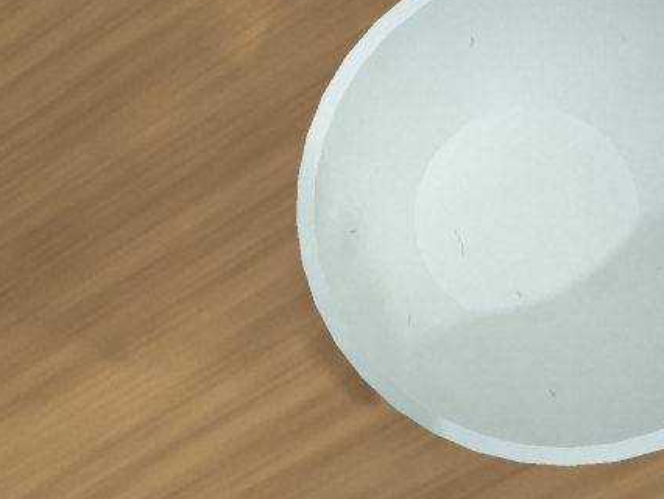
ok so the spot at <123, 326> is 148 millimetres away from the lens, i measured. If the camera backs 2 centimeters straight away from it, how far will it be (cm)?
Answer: 16.8 centimeters
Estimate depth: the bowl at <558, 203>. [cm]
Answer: 13.6 centimeters
